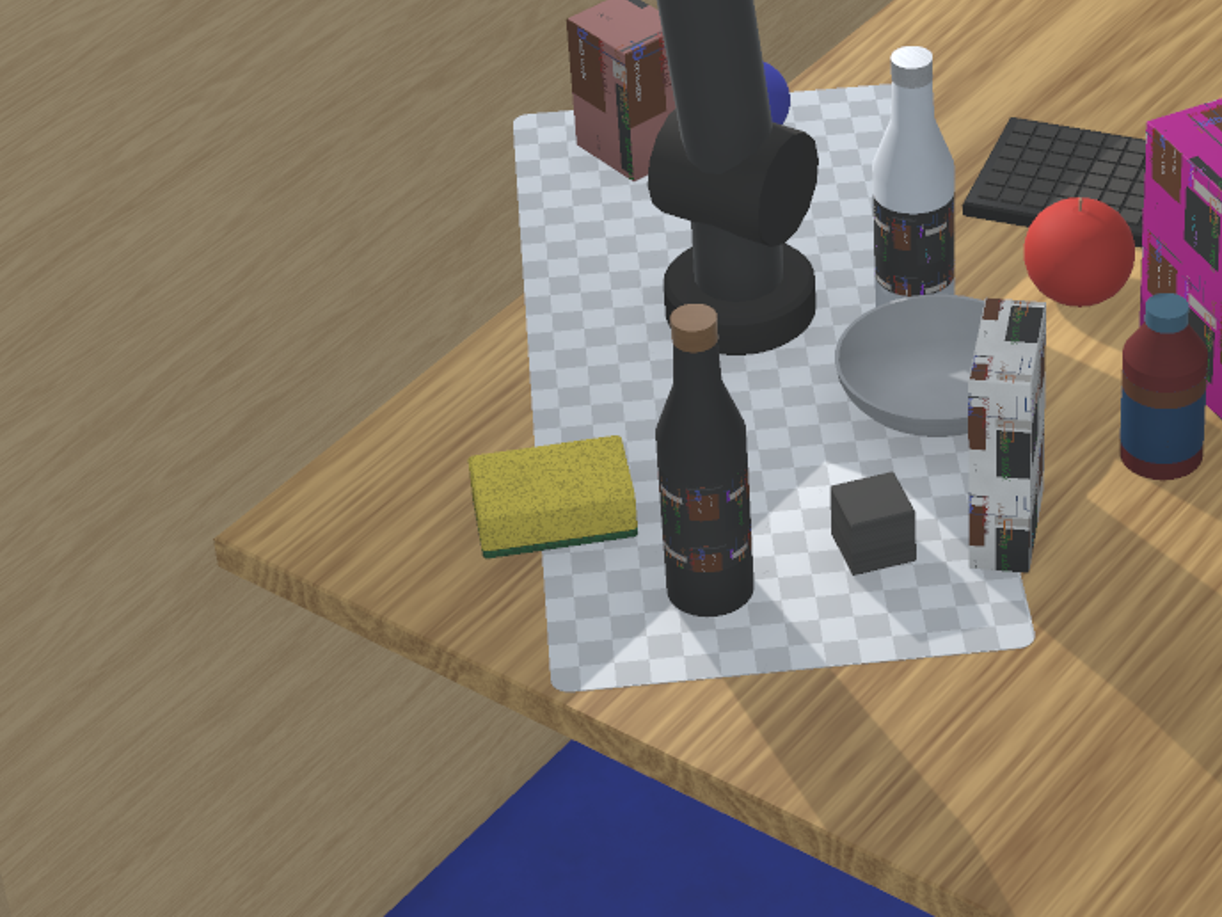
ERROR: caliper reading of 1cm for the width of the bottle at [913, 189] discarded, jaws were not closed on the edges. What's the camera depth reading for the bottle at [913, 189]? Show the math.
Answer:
Actual span ≈ 5.8 cm
Opposite edges: (872, 177), (952, 175)
Span in pixels = √((952 - 872)² + (177 - 175)²) = 80 px
Focal length ≈ 3410 px
Depth = focal length × actual span / span in pixels = 3410 × 5.8 / 80 = 247.2 cm
